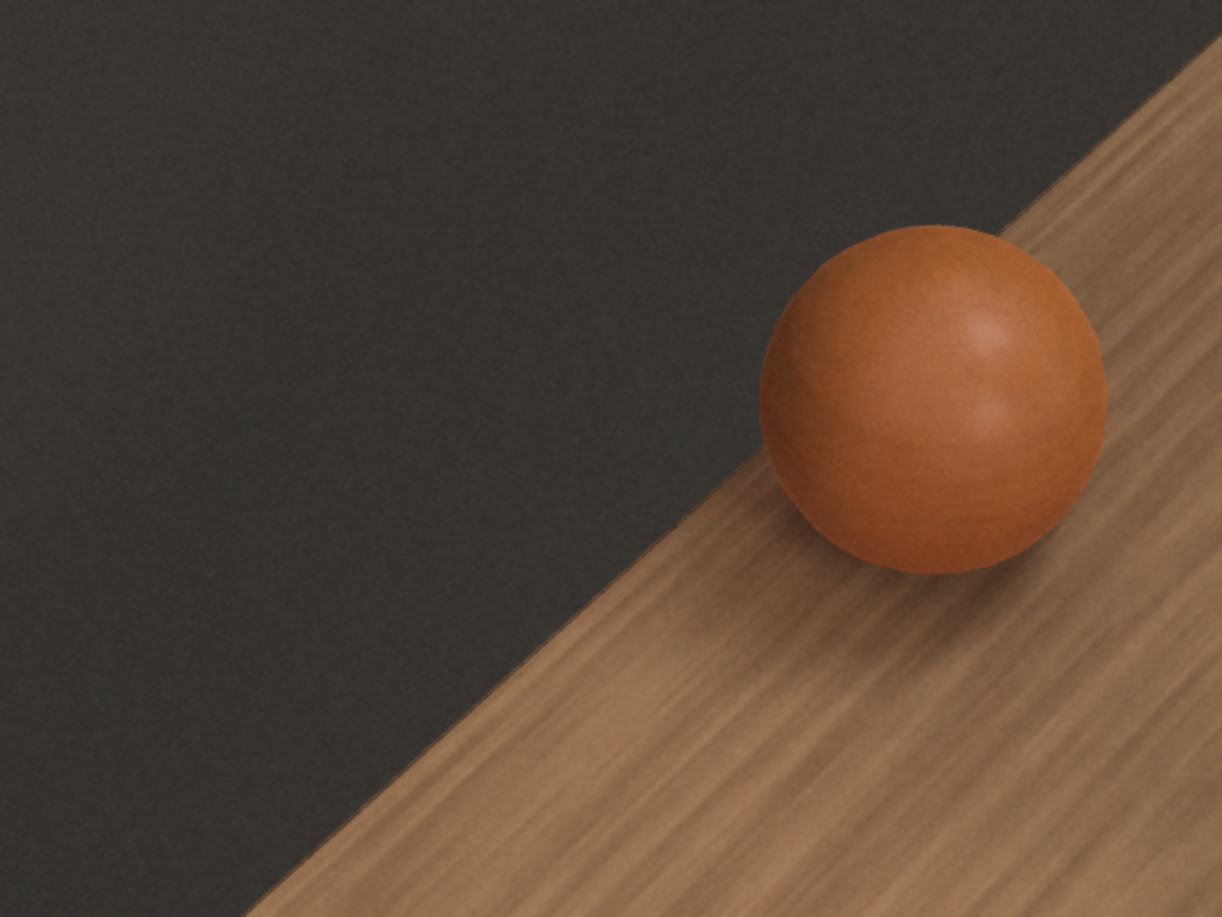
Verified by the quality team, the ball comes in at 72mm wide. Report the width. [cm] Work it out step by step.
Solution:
True span = 7.2 cm, as given
So the width is 7.2 cm.
